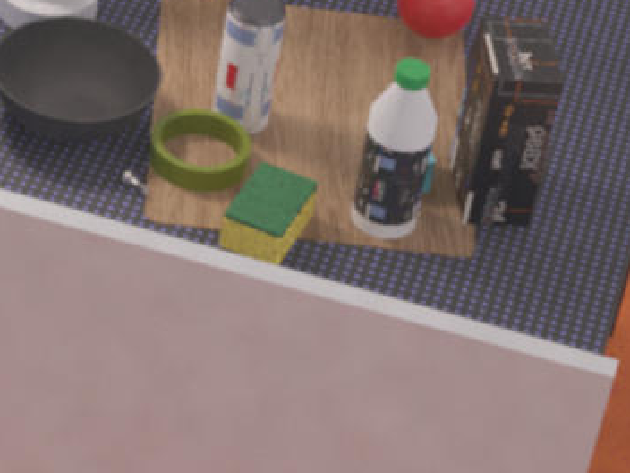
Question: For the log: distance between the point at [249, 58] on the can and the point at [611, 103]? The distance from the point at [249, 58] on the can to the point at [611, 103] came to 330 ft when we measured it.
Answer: That 330 ft doesn't fit this picture. I'd estimate 1.3 ft.

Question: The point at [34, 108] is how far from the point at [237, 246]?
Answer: roughly 0.8 ft

